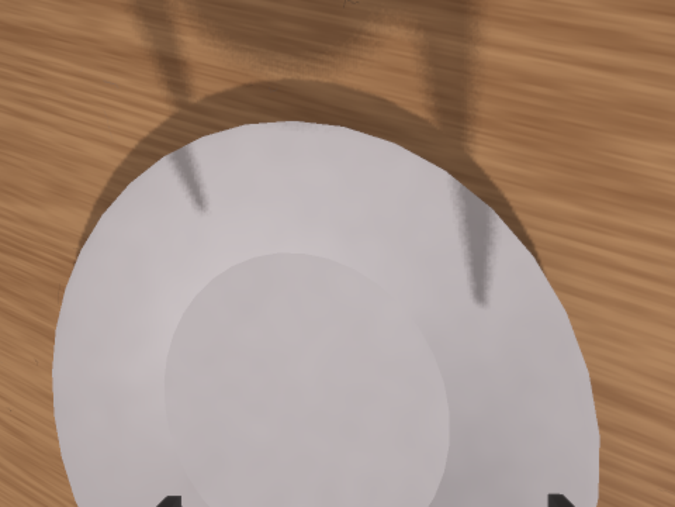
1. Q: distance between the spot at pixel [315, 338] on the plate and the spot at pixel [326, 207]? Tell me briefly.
About 42 millimeters, straight-line.
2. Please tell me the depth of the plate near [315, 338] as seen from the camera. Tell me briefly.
Close to 166 millimeters.
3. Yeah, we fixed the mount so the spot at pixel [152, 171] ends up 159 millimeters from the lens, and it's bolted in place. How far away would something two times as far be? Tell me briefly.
That would be 318 millimeters.
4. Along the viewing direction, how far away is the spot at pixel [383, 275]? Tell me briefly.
The depth is 144 millimeters.
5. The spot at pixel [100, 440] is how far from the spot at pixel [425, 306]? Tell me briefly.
It comes to 119 millimeters.
